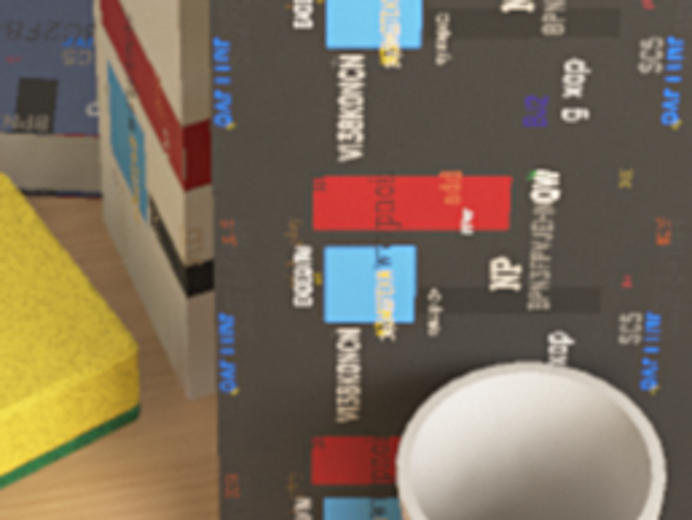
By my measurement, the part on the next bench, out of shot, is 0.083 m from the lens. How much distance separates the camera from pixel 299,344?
1.39 m.
